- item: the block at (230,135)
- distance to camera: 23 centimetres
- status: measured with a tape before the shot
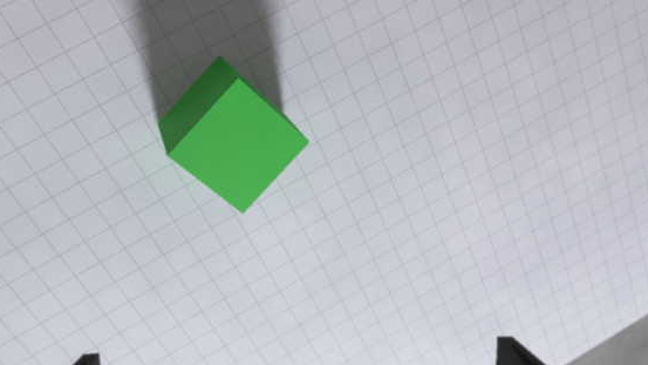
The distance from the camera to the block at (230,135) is 23 centimetres.
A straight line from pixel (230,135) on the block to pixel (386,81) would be 8.2 centimetres long.
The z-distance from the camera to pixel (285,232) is 29.4 centimetres.
